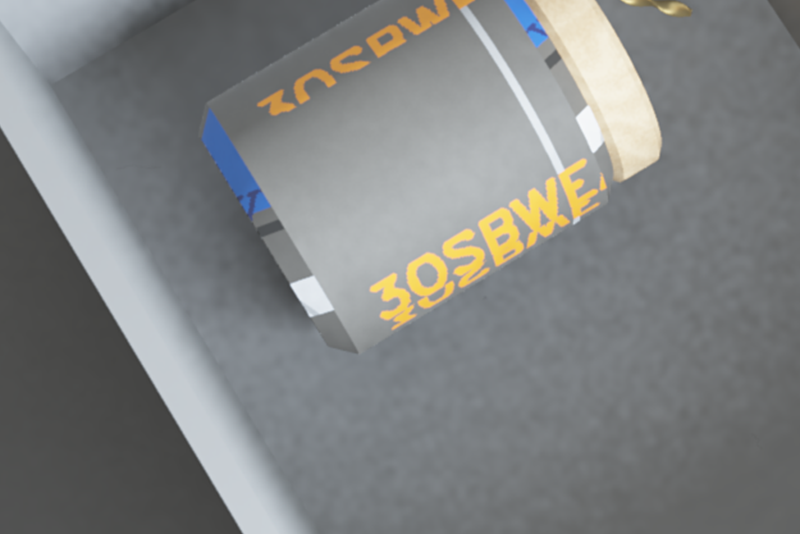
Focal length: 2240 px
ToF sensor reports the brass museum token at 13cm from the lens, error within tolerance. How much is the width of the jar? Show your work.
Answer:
Depth ≈ 56.4 cm
Edges: (263, 240), (612, 28)
Apparent span = √((612 - 263)² + (240 - 28)²) = 408 px
True span = depth · apparent span / focal length = 56.4 · 408 / 2240 = 10.3 cm
